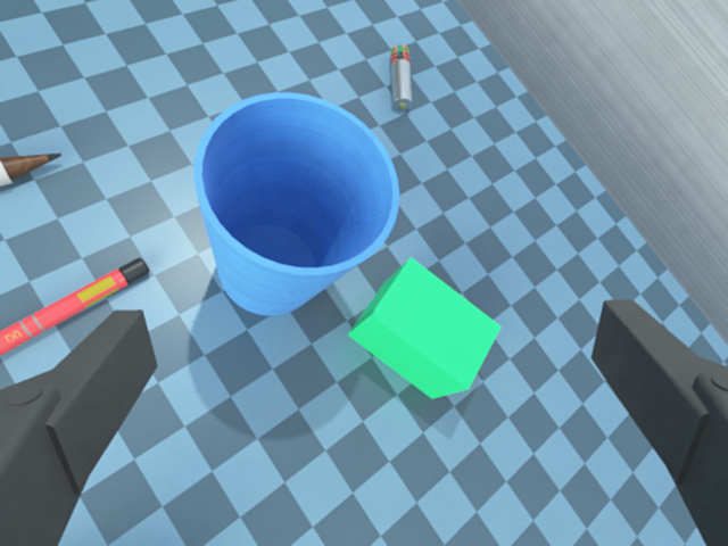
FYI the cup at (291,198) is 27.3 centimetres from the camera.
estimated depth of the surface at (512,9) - 64.7 centimetres.
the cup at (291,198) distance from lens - 27.3 centimetres.
